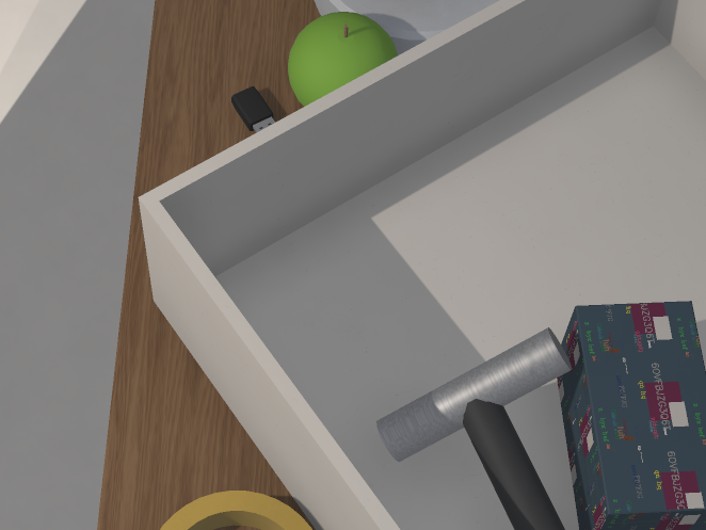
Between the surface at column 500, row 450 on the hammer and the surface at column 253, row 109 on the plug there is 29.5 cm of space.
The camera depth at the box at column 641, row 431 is 82.3 cm.
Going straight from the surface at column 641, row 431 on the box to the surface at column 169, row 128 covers 36.9 cm.
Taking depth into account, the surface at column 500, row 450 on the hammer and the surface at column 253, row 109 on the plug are 29.5 cm apart.
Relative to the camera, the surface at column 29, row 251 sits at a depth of 176.6 cm.
